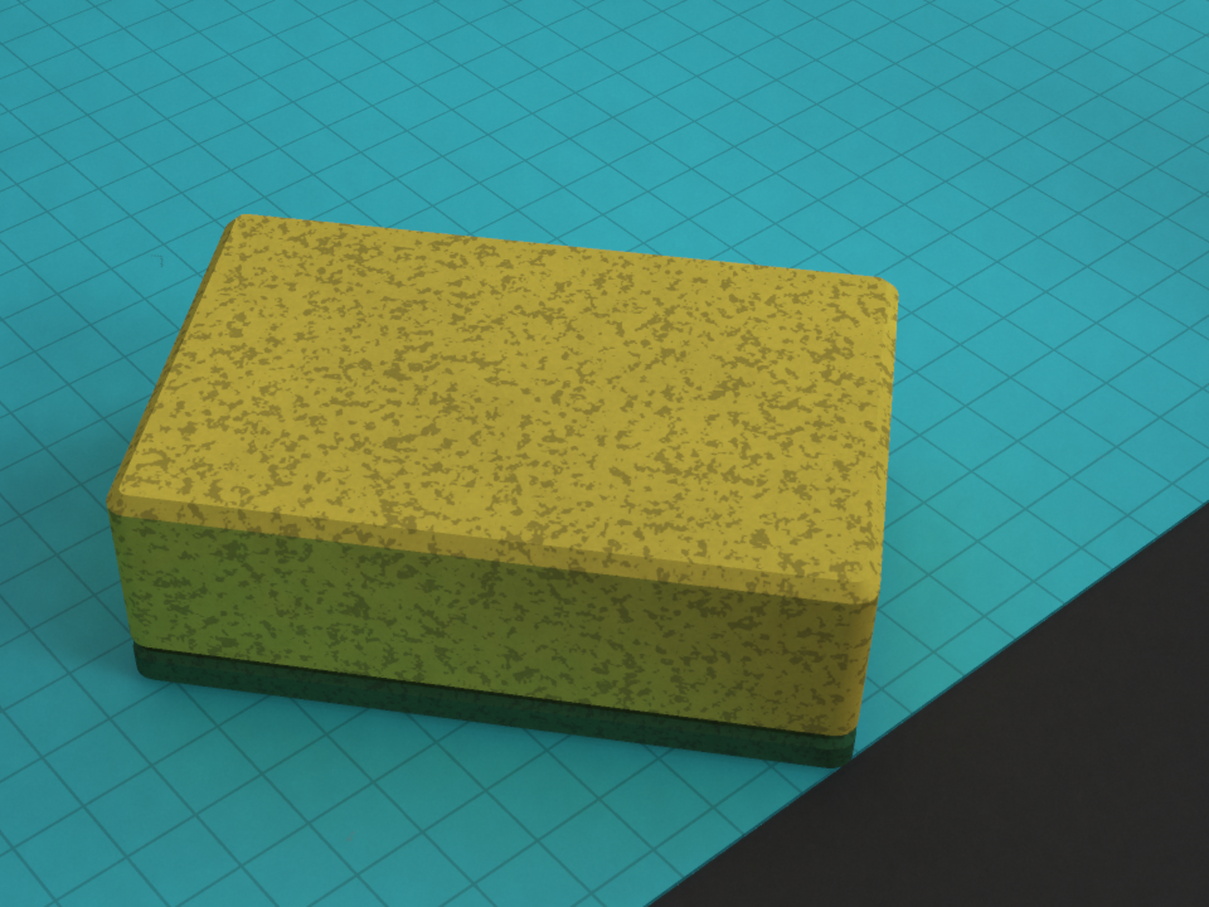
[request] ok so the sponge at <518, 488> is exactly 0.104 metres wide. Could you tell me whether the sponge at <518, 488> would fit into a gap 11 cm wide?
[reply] Yes
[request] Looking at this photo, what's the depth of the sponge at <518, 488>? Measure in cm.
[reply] 29.3
